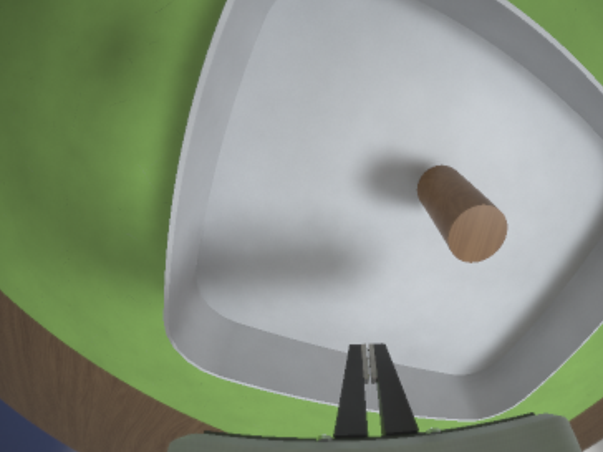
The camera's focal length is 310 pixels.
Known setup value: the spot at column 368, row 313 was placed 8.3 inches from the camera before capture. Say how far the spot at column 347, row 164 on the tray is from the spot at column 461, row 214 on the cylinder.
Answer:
About 2.8 inches
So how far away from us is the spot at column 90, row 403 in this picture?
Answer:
About 67.9 inches
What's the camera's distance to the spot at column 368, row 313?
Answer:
8.3 inches
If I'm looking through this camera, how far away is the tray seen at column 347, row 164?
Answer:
About 6.5 inches
